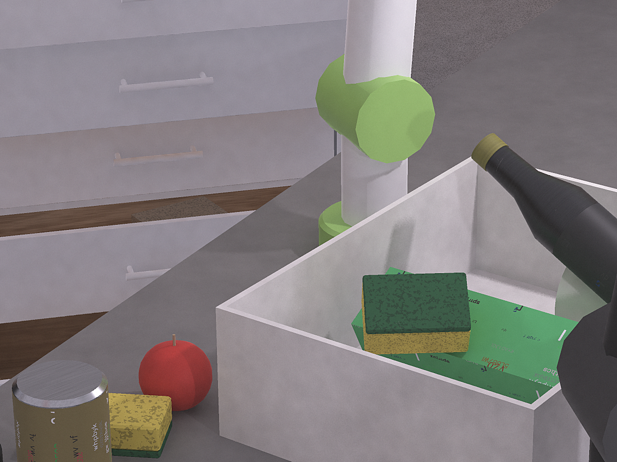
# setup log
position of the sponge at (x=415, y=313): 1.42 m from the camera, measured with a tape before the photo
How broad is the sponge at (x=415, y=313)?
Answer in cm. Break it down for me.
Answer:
Depth ≈ 142.0 cm (as stated)
Opposite edges: (362, 315), (469, 312)
Size in the image = sqrt((469 - 362)^2 + (315 - 312)^2) = 107 px
Focal length ≈ 2190 px
True size = depth * size in the image / focal length = 142.0 * 107 / 2190 = 6.9 cm
